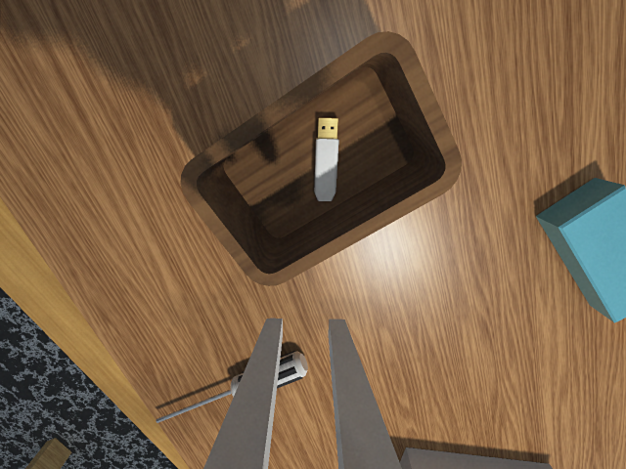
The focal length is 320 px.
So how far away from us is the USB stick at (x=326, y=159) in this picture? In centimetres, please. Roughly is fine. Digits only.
20
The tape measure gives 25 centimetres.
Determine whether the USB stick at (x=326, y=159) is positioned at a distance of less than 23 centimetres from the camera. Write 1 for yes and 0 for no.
0
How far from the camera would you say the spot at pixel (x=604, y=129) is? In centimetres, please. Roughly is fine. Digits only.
26
